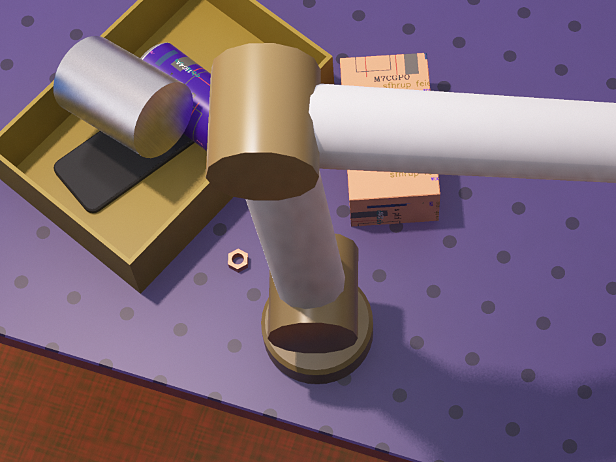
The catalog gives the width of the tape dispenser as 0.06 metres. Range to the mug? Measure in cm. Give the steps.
True span ≈ 8.1 cm
Endpoints: (101, 131), (144, 60)
Apparent span = √((144 − 101)² + (131 − 60)²) = 83 px
Focal length ≈ 1640 px
Depth = focal length × true span ÷ apparent span = 1640 × 8.1 ÷ 83 = 160.0 cm
